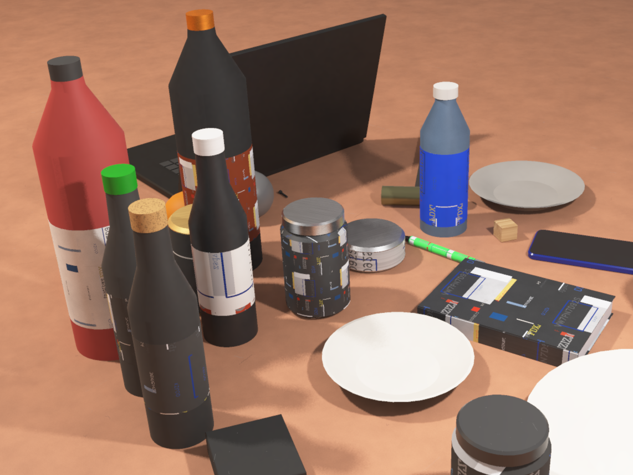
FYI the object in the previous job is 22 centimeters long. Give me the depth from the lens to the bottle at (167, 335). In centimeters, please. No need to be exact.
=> 73
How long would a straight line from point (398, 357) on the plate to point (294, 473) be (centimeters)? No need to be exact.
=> 21
